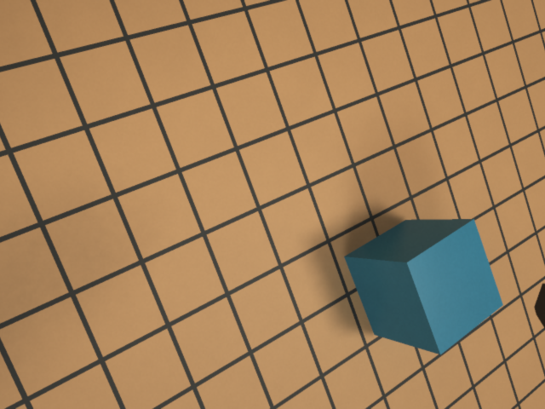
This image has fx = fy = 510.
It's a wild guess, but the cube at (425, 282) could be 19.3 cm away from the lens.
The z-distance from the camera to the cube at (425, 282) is 15.3 cm.
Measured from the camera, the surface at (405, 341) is 16.8 cm away.
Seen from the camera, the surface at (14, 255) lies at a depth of 13 cm.
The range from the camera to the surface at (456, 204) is 20.4 cm.
